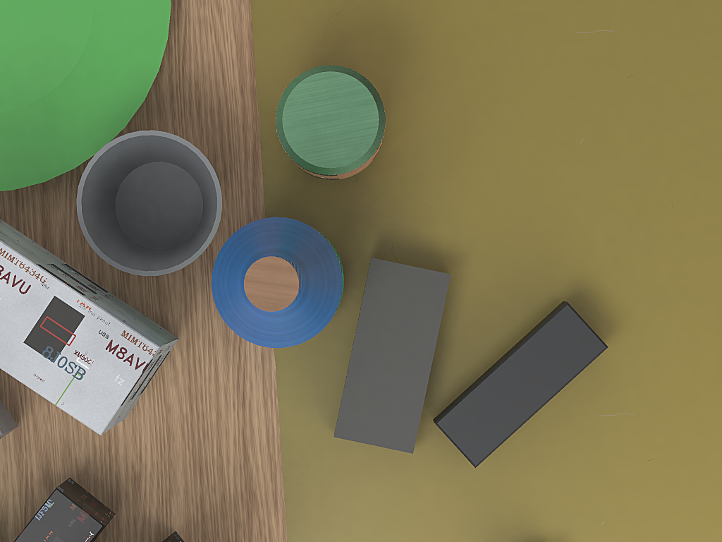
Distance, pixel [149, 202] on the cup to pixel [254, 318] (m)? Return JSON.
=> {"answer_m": 0.24}
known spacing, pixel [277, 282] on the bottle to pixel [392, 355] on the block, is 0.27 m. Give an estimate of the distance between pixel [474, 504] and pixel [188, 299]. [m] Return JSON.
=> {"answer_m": 0.22}
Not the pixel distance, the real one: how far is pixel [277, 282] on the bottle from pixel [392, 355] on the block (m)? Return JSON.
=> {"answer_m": 0.27}
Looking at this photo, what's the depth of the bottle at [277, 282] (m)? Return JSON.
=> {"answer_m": 1.71}
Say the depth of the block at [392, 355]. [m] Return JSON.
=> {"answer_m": 1.97}
